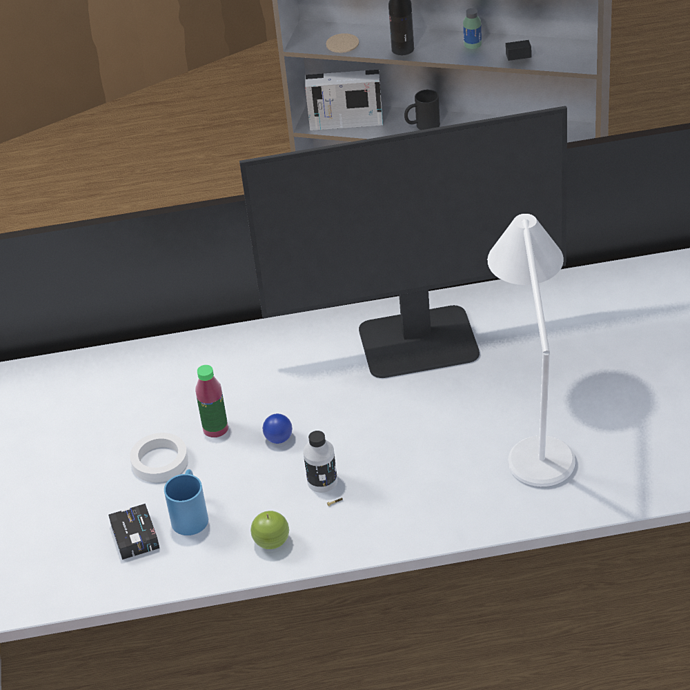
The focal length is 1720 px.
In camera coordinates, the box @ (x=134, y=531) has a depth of 308 cm.
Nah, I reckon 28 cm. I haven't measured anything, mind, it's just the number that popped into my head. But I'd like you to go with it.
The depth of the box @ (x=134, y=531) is 308 cm.
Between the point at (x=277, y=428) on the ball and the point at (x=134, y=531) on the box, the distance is 34 cm.
